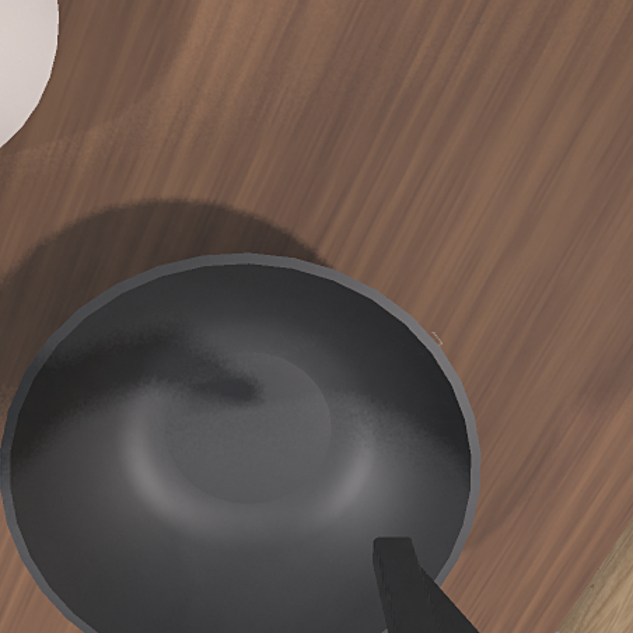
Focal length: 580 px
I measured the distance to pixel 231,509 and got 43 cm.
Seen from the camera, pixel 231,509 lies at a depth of 43 cm.
